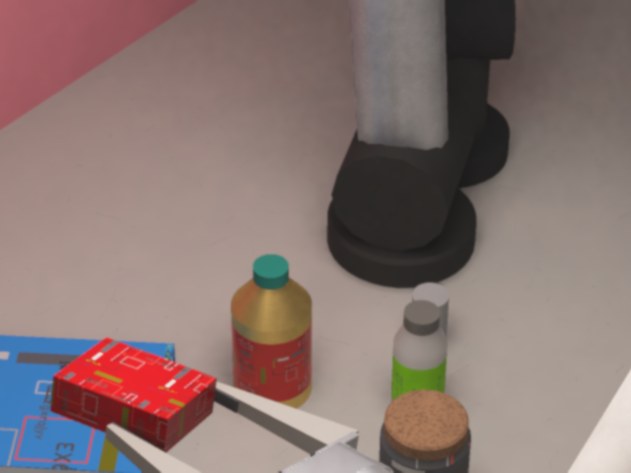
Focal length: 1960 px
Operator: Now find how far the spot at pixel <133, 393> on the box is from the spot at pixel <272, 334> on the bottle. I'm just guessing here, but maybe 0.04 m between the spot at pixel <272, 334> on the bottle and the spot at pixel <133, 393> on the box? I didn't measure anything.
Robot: Straight line: 0.36 m.
